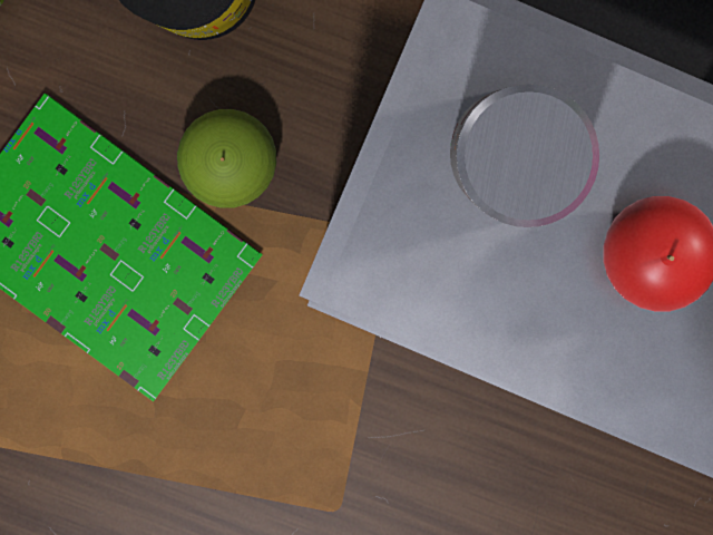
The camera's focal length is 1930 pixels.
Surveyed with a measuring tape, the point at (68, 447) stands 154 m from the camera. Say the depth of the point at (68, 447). About 154 centimeters, going by the photo. Is 154 m a typo?
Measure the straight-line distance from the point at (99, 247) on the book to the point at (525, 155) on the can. around 60 centimeters
